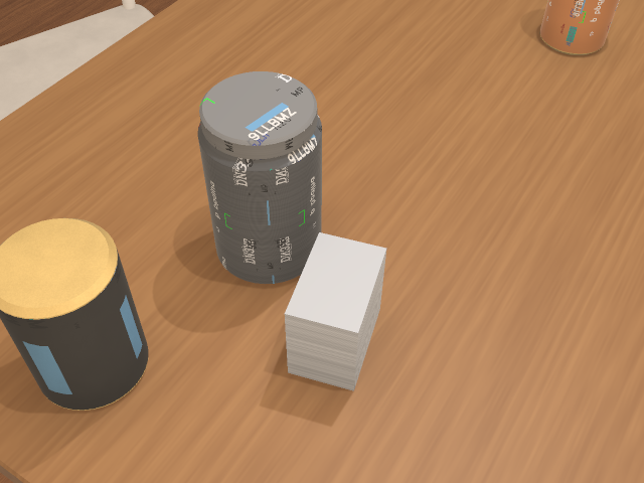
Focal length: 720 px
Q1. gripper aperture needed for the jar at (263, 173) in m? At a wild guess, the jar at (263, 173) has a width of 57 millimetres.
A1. 0.077

